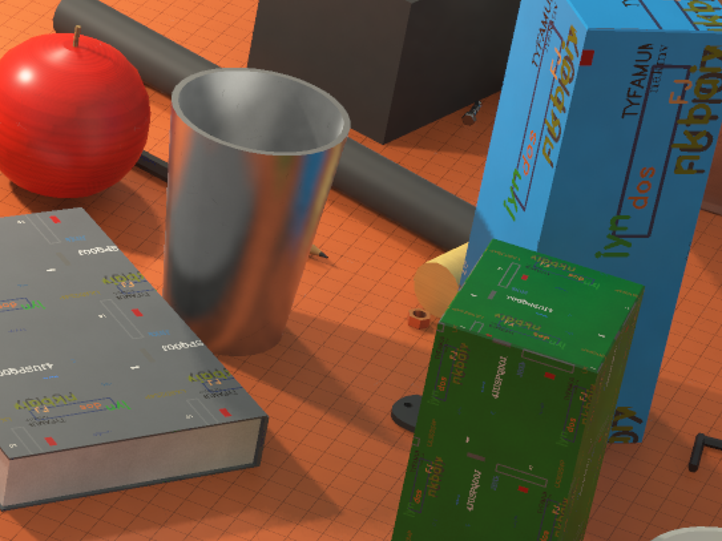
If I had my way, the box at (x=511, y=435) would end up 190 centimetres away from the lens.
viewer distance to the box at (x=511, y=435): 146 centimetres
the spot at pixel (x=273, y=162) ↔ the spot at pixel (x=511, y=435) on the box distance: 19 centimetres
